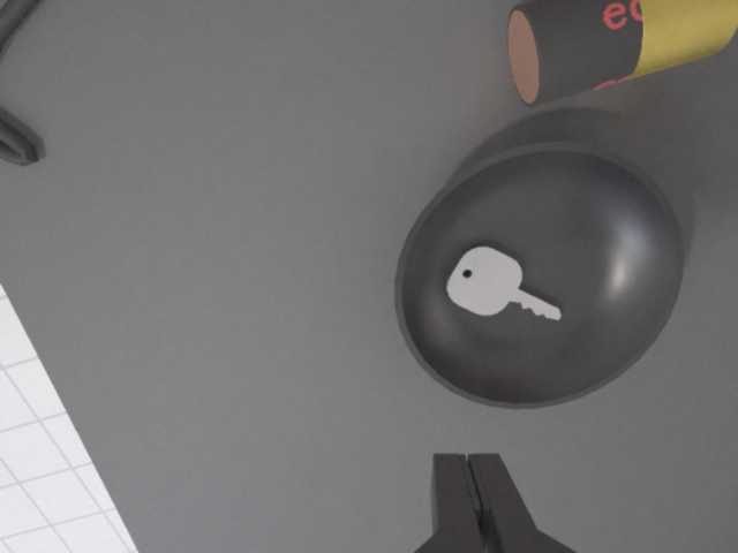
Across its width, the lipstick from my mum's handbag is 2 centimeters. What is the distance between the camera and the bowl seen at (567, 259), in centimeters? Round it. Around 20 centimeters
